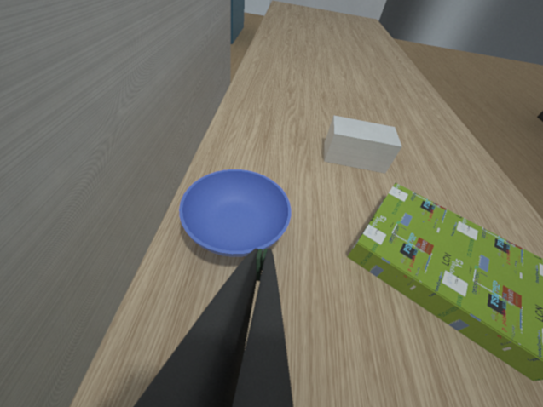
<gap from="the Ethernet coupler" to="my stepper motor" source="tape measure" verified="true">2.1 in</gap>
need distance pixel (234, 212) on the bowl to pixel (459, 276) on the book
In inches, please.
Estimated: 9.2 in.

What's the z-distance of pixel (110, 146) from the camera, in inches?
The camera is 18.5 in from pixel (110, 146).

